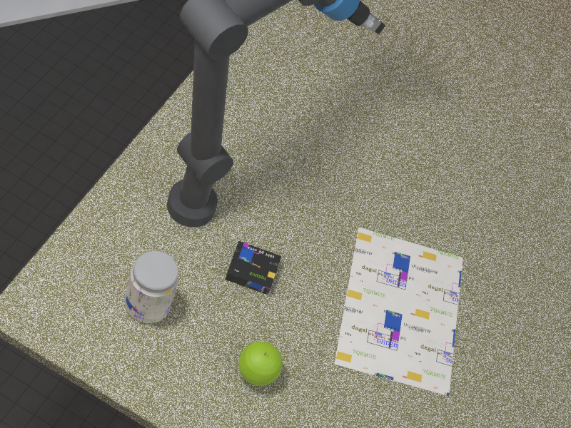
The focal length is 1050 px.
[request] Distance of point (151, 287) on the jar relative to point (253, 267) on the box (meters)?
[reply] Somewhere around 0.24 metres.
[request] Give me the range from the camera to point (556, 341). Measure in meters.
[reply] 1.96 metres or so.
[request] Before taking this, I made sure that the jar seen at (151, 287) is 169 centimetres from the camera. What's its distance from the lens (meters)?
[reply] 1.69 metres, as you mentioned.
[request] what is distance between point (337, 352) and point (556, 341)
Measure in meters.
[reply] Straight line: 0.43 metres.
